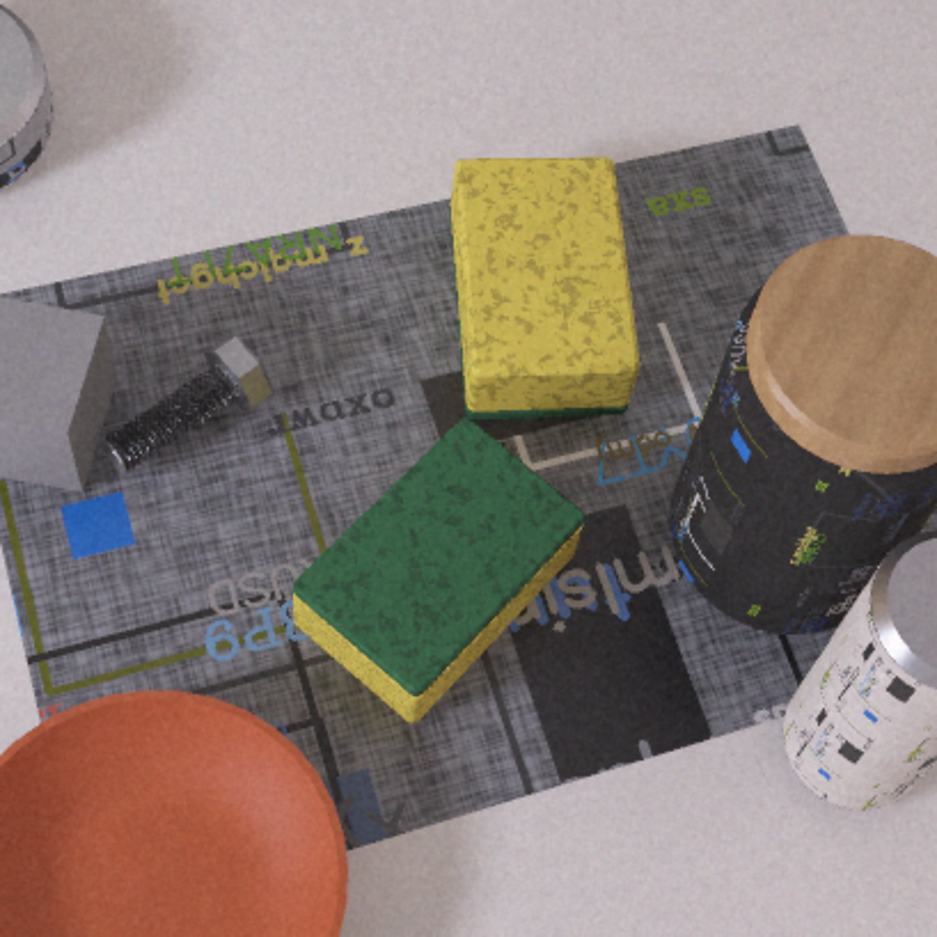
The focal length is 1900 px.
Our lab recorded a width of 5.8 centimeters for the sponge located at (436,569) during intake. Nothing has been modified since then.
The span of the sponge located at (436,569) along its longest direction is 8.8 centimeters.
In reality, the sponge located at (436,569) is 5.8 centimeters wide.
